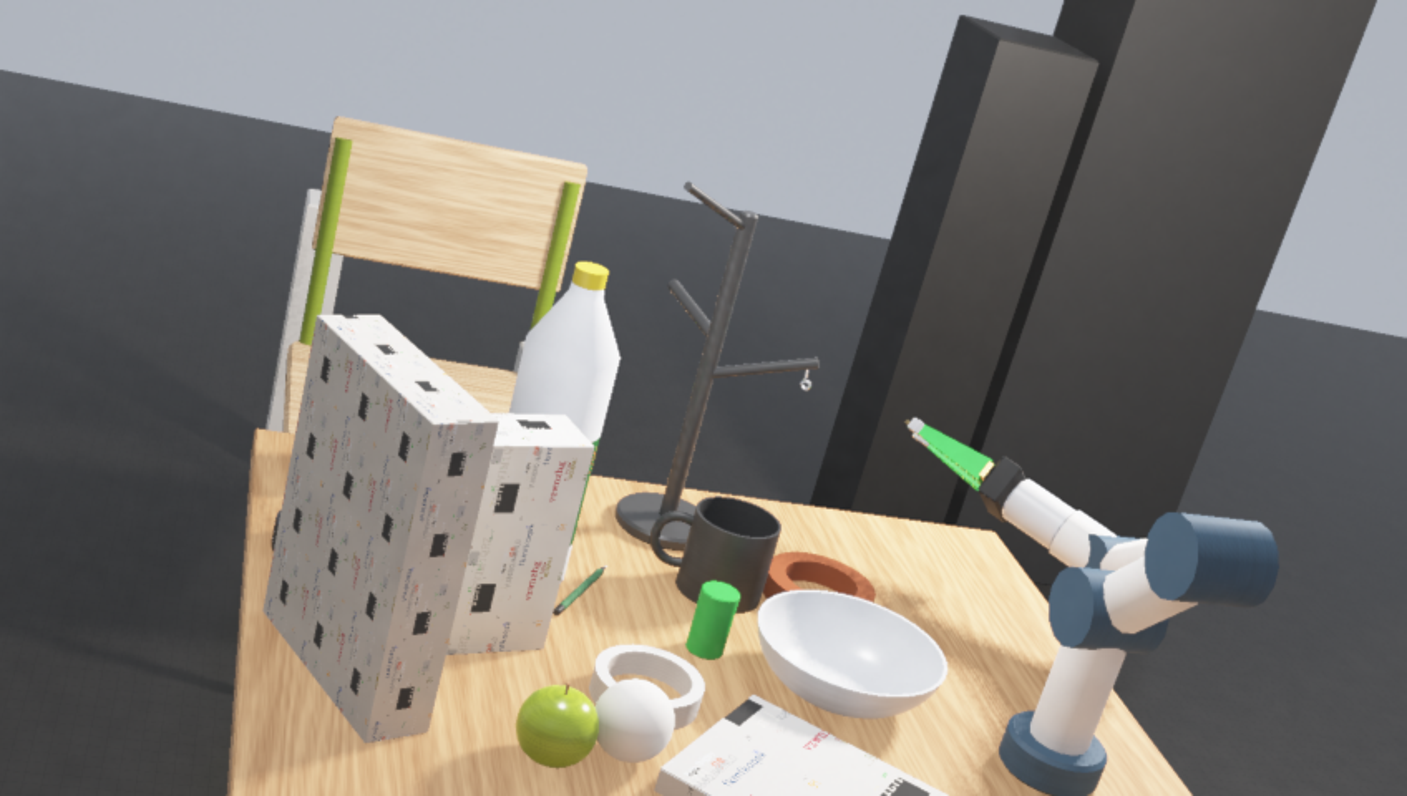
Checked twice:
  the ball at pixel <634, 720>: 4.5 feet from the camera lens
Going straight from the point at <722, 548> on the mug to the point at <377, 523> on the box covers 1.5 feet.
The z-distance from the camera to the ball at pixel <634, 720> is 4.5 feet.
